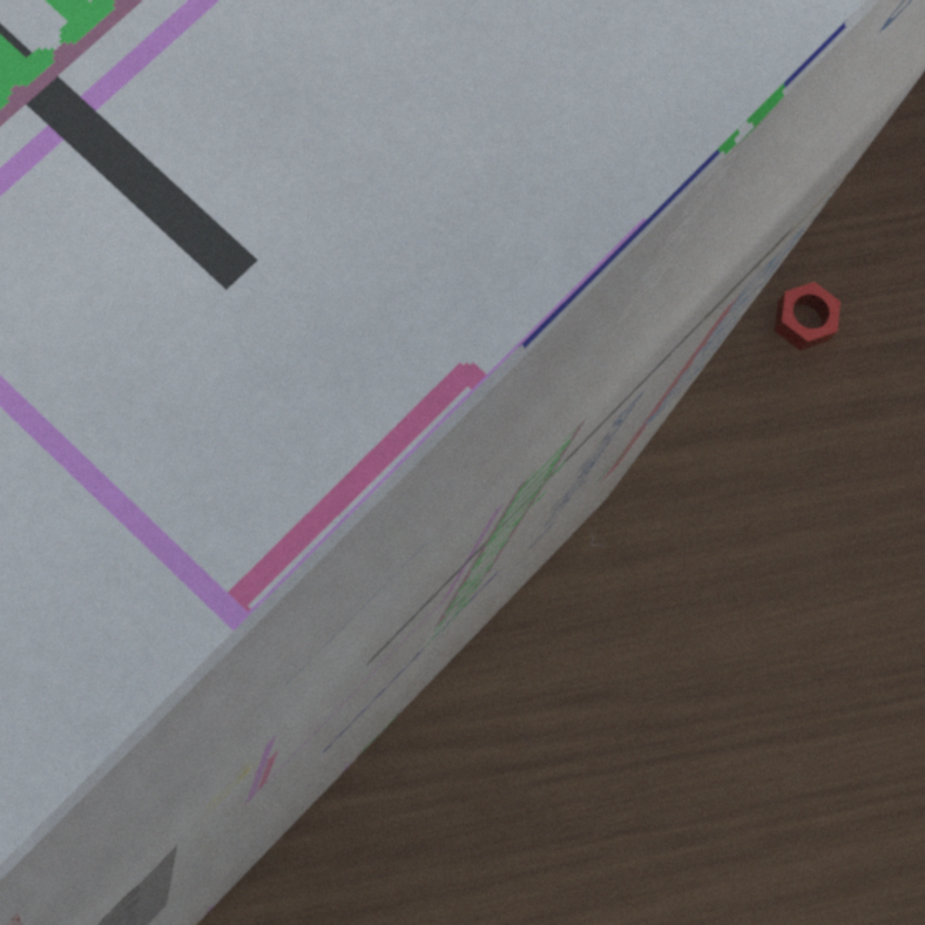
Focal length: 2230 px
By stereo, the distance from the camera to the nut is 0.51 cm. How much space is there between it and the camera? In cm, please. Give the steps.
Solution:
0.51 cm can't be right, so I'll go by the picture.
Real span: about 1.4 cm
Edge pixels: (782, 297), (832, 336)
Span in the image = sqrt((832 - 782)^2 + (336 - 297)^2) = 63 px
Distance = focal length * real span / span in the image = 2230 * 1.4 / 63 = 49.6 cm
